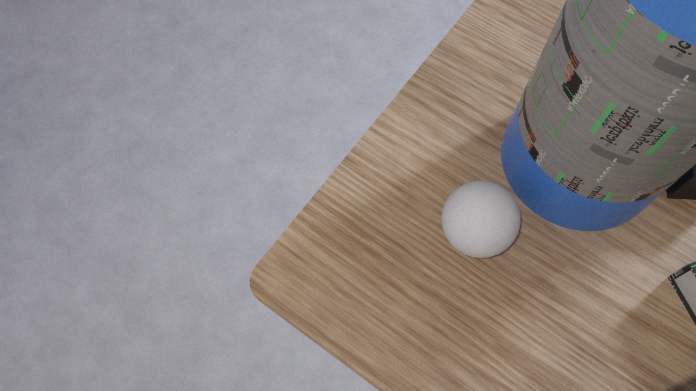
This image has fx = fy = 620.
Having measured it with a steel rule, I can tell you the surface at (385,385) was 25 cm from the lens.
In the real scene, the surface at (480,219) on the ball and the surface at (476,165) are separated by 5 cm, point to point.
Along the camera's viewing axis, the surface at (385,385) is 25 cm out.
